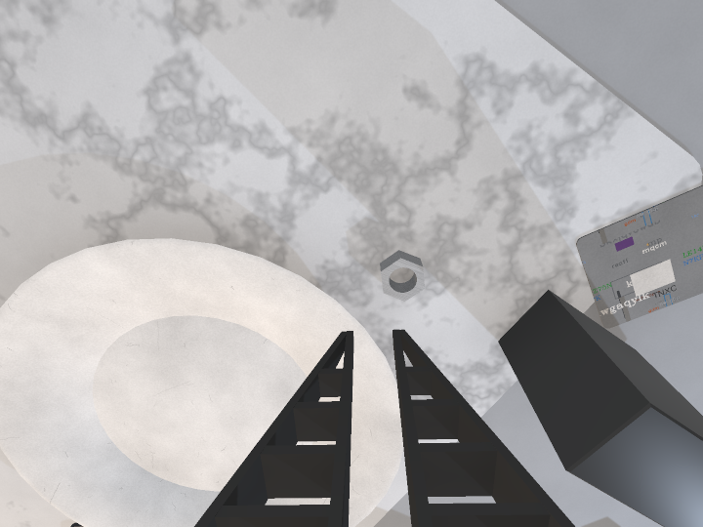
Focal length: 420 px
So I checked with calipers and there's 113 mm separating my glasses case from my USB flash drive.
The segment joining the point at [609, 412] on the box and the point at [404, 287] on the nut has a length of 93 mm.
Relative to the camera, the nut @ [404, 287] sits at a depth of 201 mm.
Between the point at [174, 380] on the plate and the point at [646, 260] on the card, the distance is 243 mm.
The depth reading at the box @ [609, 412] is 143 mm.
